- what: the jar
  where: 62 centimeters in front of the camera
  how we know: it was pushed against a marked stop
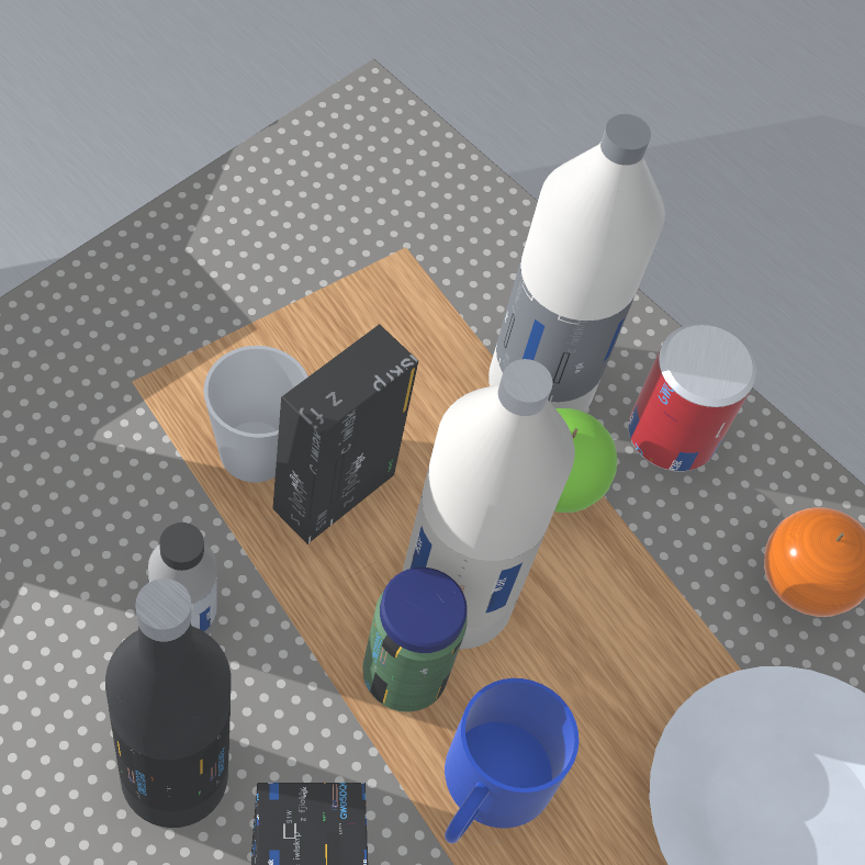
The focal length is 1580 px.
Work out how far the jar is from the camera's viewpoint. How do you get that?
Depth = 62.0 cm (given)
So the depth is 62.0 cm.
